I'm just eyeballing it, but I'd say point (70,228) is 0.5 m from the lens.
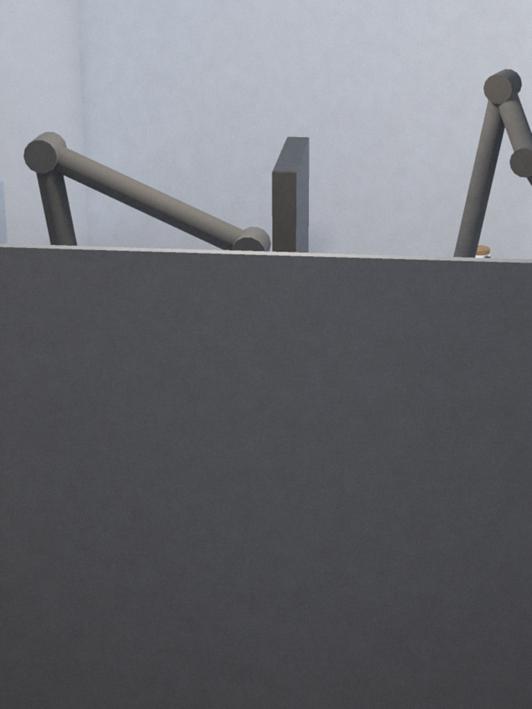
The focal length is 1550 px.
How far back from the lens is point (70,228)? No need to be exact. 3.3 m.
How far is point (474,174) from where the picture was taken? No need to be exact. 3.3 m.
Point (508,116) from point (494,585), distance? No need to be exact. 1 m.
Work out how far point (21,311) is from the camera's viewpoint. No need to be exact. 2.8 m.
